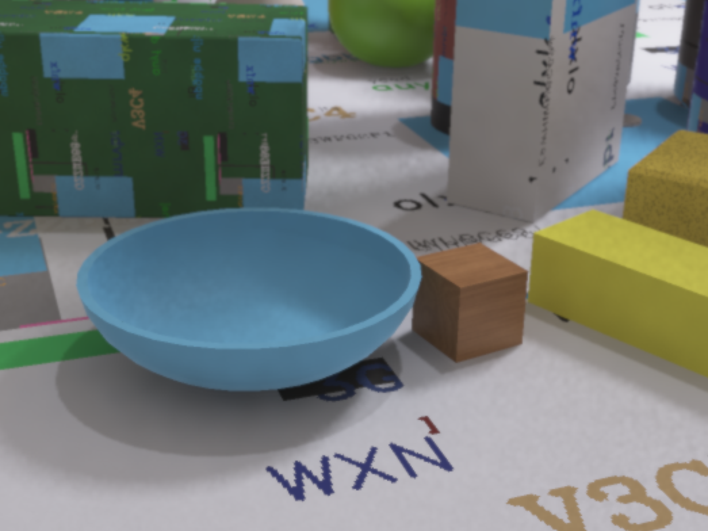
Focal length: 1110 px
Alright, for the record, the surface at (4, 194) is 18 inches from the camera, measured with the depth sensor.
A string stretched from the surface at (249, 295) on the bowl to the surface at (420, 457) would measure 4.2 inches.
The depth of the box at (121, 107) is 17.4 inches.
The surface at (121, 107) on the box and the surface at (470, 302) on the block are 6.9 inches apart.
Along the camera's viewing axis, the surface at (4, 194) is 18 inches out.
